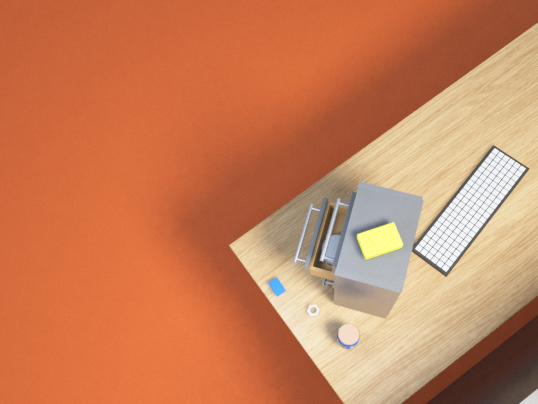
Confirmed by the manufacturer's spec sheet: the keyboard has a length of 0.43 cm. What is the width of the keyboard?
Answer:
0.13 meters
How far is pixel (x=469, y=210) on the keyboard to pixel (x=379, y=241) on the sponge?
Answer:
0.57 meters
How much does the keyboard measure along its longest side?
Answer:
Roughly 0.43 meters. The 0.43 cm figure must have the wrong number or unit.
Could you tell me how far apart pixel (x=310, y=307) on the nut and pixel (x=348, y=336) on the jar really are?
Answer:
0.17 meters
